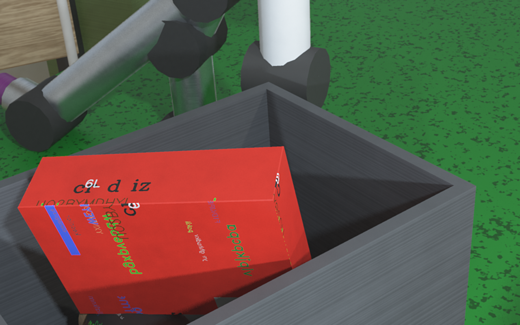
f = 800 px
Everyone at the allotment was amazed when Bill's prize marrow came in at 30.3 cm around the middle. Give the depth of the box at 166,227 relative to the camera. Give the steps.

True size ≈ 22.4 cm
Endpoints: (36, 239), (303, 227)
Size in pixels = sqrt((303 - 36)^2 + (239 - 227)^2) = 267 px
Depth = focal length * true size / size in pixels = 800 * 22.4 / 267 = 67.1 cm
